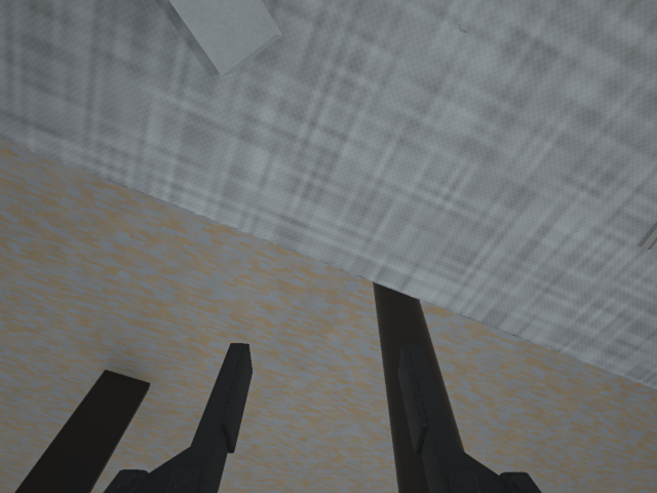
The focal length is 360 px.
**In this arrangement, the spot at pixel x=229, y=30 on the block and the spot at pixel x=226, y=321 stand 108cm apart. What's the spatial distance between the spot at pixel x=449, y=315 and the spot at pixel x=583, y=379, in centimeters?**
53.2

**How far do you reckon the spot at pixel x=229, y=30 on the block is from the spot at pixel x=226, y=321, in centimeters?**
108

